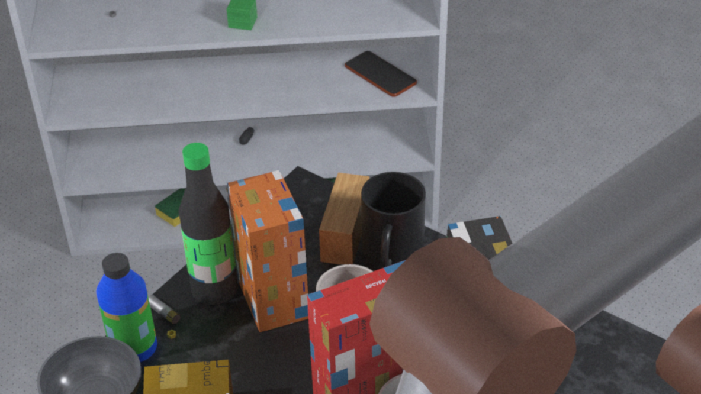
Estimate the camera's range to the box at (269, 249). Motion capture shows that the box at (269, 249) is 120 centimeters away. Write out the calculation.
Distance from the camera ≈ 120.0 cm (given)
No estimate is needed, so the answer is 120.0 cm.
